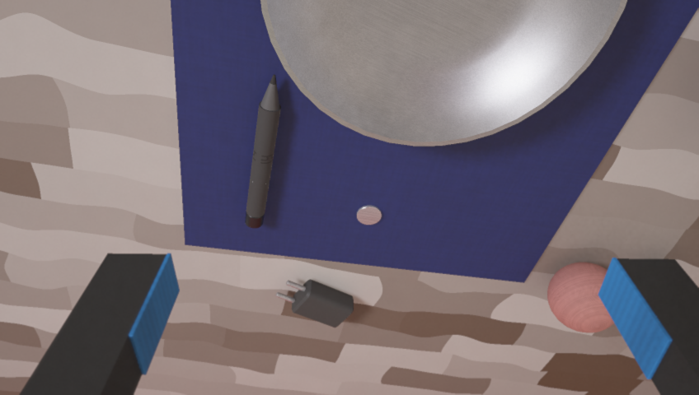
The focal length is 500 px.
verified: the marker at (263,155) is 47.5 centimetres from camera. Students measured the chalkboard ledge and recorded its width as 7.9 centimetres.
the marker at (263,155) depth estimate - 47.5 centimetres
